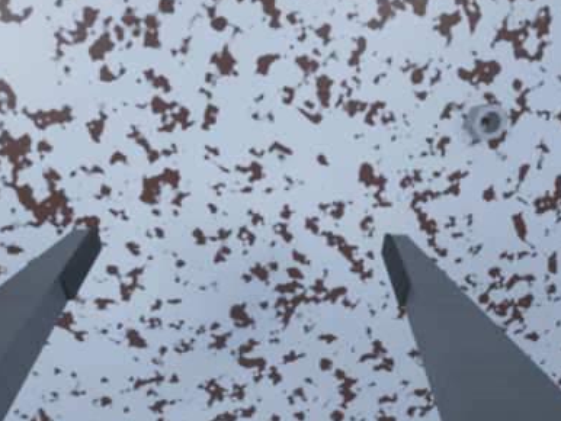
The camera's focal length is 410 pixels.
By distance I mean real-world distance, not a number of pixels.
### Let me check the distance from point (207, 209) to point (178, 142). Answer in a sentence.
I get 3.5 cm.

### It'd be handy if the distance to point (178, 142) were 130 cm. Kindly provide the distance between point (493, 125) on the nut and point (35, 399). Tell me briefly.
Around 27.2 cm, point to point.

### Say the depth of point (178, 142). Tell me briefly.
About 18.9 cm from the camera.

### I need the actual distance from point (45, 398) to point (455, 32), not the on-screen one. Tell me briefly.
Just about 27.4 cm.

